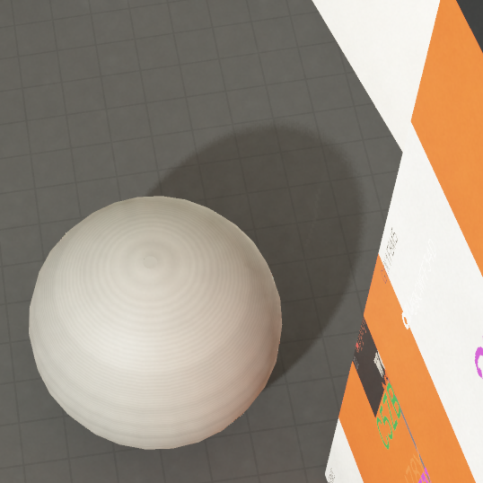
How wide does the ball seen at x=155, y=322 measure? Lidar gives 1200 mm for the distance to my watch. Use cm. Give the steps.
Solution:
Distance ≈ 29.0 cm
Edges: (66, 411), (244, 233)
Size in pixels = √((244 - 66)² + (411 - 233)²) = 252 px
Focal length ≈ 1330 px
Actual size = distance · size in pixels / focal length = 29.0 · 252 / 1330 = 5.5 cm
